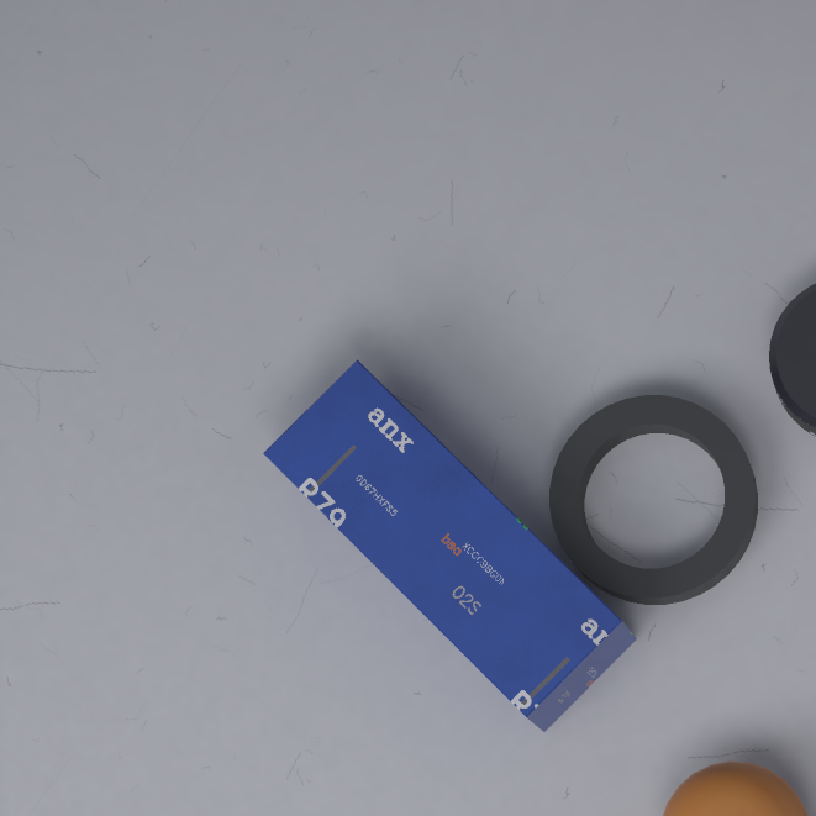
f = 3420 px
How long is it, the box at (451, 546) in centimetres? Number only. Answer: 20
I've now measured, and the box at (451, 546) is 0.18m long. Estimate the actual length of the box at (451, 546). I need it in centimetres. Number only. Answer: 18
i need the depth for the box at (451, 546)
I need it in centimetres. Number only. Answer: 154
